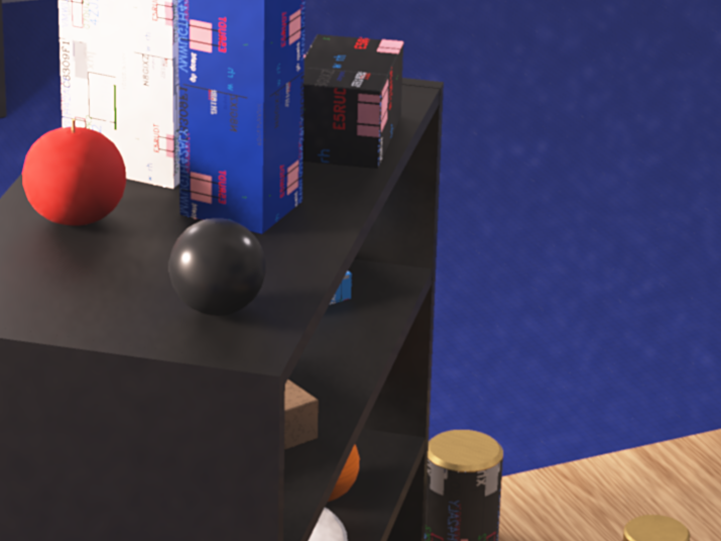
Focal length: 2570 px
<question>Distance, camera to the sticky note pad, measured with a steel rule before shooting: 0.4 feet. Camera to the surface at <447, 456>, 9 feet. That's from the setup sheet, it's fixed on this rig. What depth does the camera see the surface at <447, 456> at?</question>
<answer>9 feet</answer>
